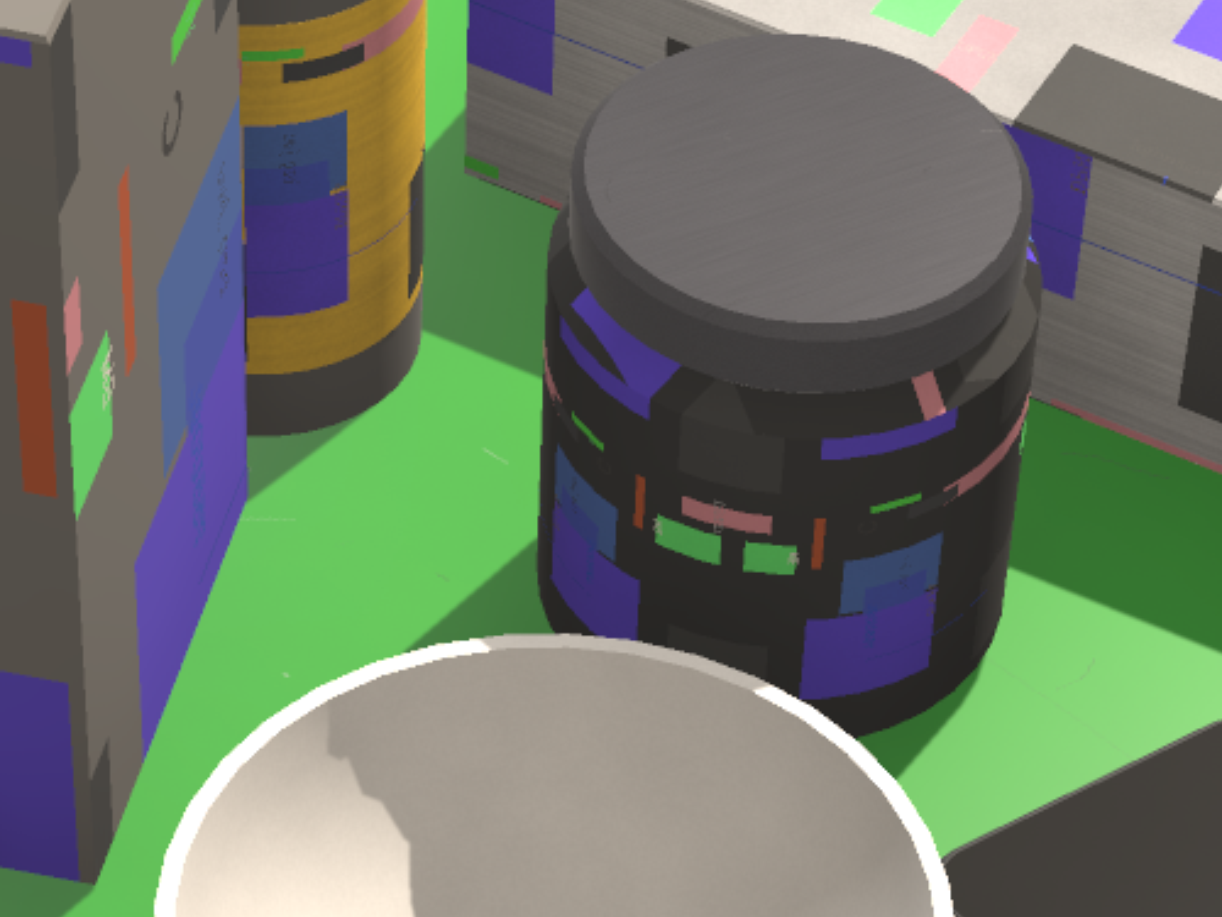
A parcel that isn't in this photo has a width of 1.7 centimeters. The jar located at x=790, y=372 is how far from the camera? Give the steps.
Real size ≈ 7.9 cm
Opposite edges: (545, 350), (1028, 410)
Size in the image = √((1028 - 545)² + (410 - 350)²) = 487 px
Focal length ≈ 5310 px
Distance = focal length × real size / size in the image = 5310 × 7.9 / 487 = 86.1 cm
